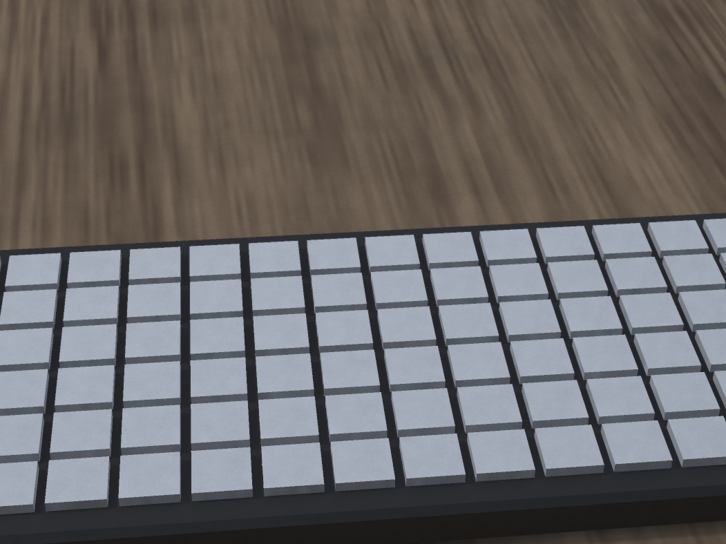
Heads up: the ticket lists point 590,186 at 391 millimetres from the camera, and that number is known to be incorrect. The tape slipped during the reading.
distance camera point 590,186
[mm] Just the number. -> 535
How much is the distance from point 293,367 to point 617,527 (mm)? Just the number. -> 103
